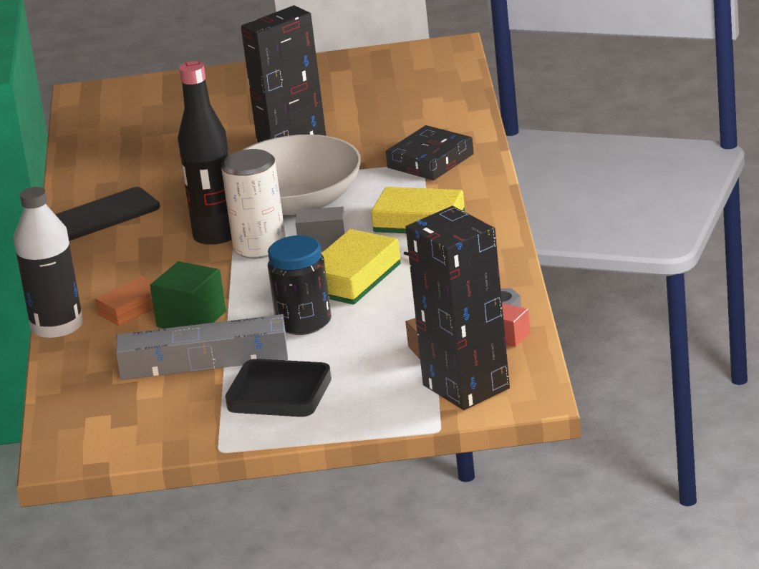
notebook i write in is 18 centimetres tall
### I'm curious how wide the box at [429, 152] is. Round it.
I'd put it at 9 centimetres.

